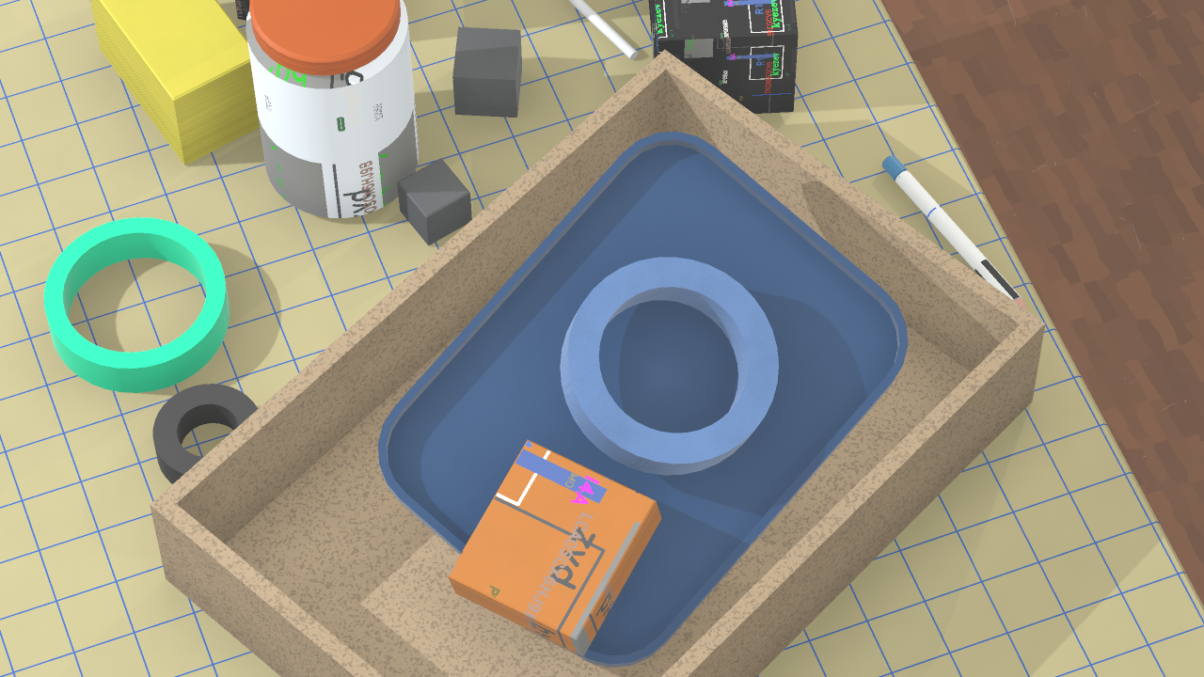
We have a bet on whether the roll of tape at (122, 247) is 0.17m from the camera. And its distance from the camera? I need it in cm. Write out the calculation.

Real span ≈ 9.5 cm
Edges: (49, 327), (225, 283)
Span in the image = √((225 - 49)² + (327 - 283)²) = 181 px
Focal length ≈ 3750 px
Depth = focal length × real span / span in the image = 3750 × 9.5 / 181 = 196.8 cm
